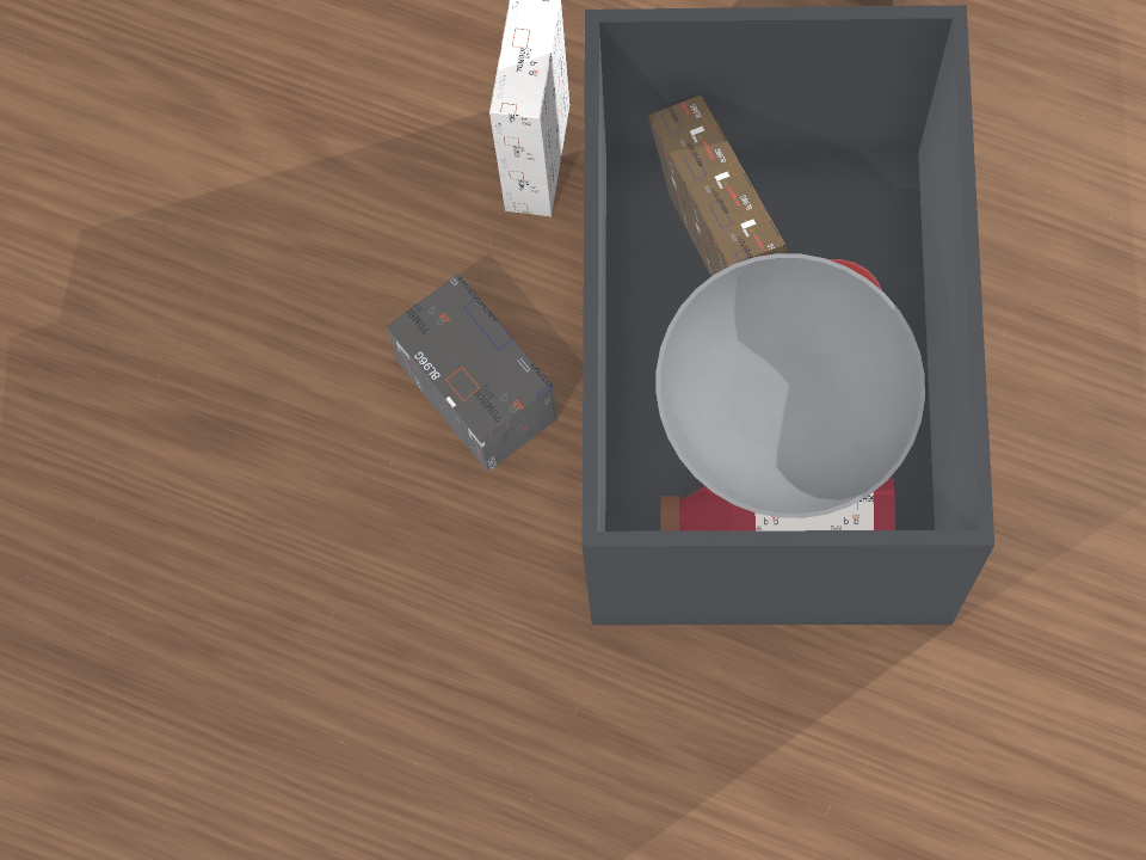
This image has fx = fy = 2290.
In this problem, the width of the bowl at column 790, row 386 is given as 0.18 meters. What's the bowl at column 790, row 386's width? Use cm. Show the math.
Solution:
Physical span = 18.0 cm (as stated)
So the width is 18.0 cm.
